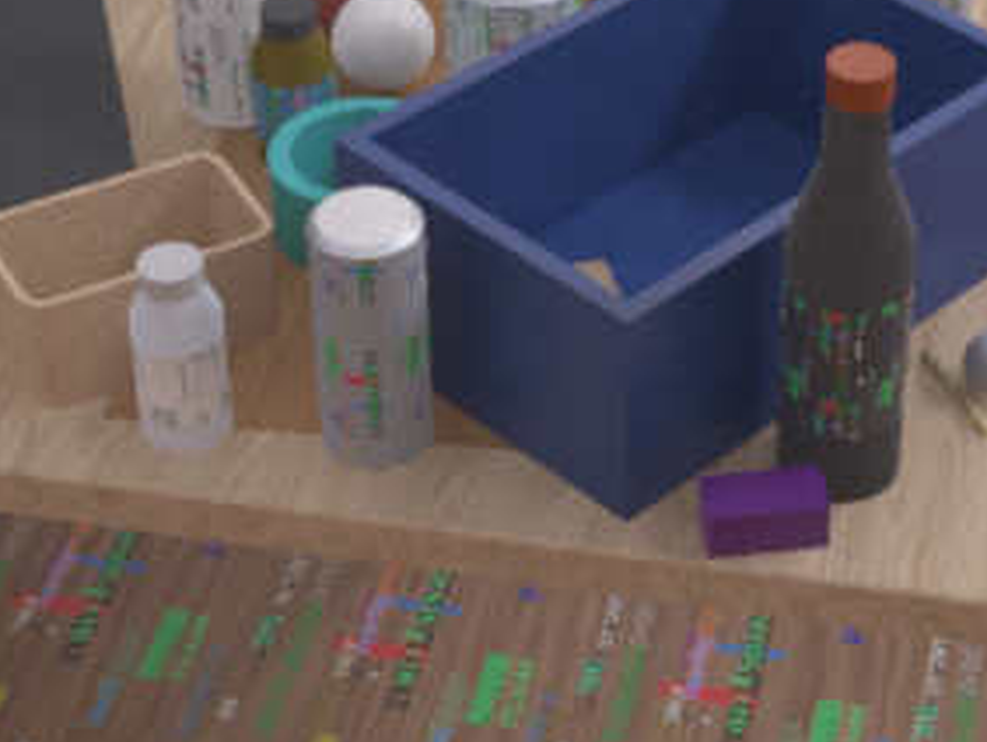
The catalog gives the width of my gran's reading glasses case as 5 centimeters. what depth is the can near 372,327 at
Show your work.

Actual size: about 5.0 cm
Edges: (316, 331), (424, 326)
Apparent size = sqrt((424 - 316)^2 + (331 - 326)^2) = 108 px
Focal length: about 2960 px
Depth = focal length * actual size / apparent size = 2960 * 5.0 / 108 = 137.0 cm
